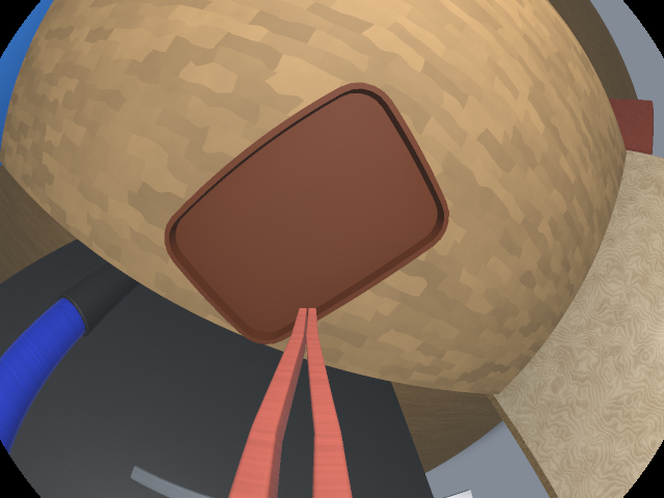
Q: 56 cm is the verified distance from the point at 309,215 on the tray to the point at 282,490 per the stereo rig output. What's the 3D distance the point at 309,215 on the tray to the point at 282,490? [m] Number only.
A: 0.56
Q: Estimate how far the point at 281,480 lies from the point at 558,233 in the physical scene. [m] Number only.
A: 0.732
